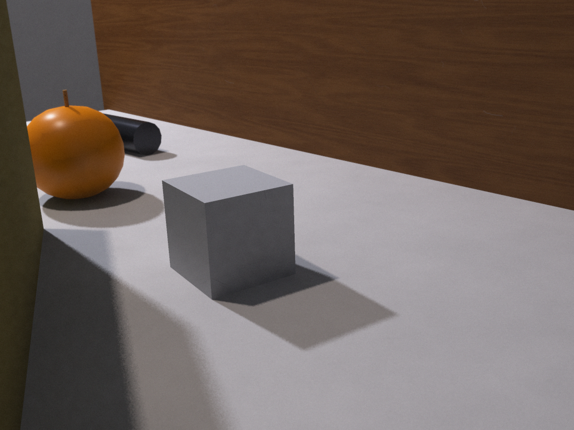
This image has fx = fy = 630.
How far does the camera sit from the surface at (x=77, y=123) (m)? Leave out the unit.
0.373
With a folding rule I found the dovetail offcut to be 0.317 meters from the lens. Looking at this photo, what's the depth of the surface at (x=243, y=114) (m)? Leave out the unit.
0.55
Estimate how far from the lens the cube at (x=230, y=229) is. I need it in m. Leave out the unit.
0.257
